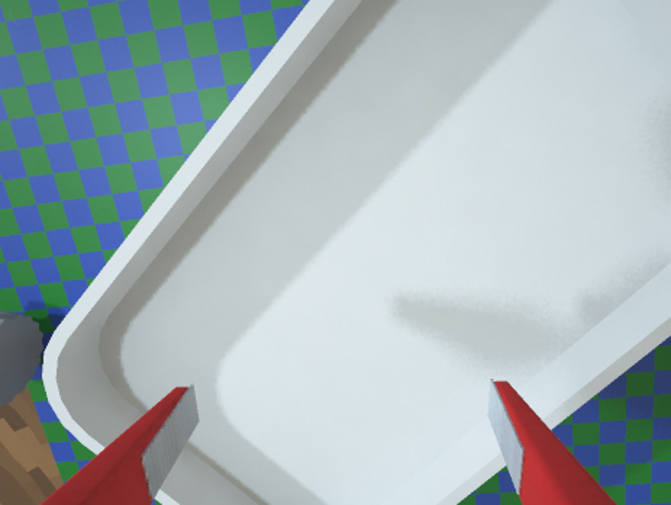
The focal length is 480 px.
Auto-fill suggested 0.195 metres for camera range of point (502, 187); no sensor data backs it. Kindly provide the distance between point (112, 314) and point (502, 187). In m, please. 0.207
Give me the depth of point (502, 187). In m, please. 0.215
